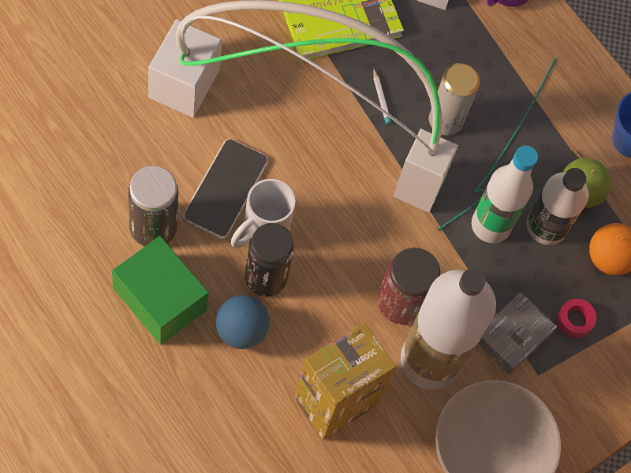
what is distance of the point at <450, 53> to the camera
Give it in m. 2.37 m
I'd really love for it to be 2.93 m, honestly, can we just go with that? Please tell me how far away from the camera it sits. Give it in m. 2.37 m
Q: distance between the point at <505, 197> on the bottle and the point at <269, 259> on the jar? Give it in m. 0.34 m
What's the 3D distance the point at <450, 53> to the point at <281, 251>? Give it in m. 0.49 m
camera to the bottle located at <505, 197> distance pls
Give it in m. 2.12 m
